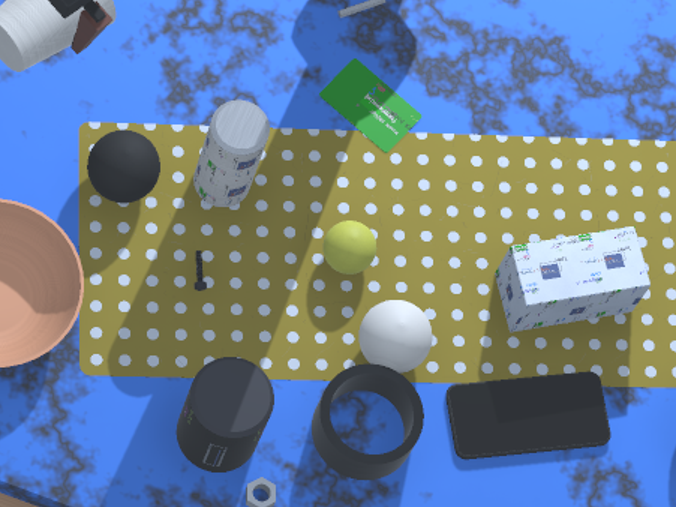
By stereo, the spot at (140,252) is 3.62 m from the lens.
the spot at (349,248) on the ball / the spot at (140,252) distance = 0.23 m
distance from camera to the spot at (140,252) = 3.62 m
